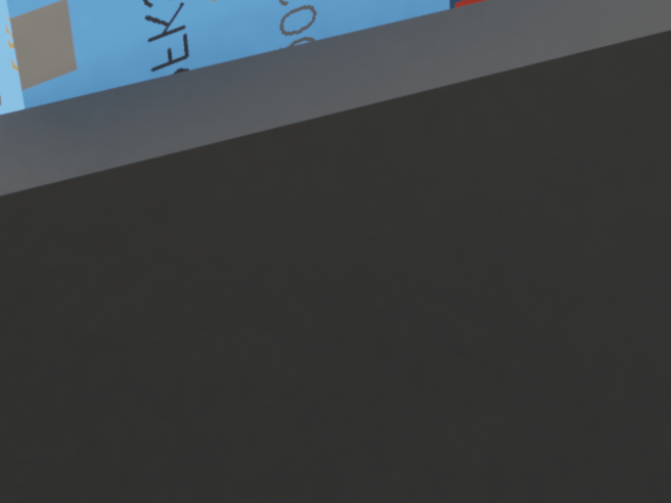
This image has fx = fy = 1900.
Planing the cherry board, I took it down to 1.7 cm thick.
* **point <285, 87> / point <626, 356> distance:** 6.2 cm
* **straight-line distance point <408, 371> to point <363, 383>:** 0.6 cm
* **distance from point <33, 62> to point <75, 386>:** 3.5 cm
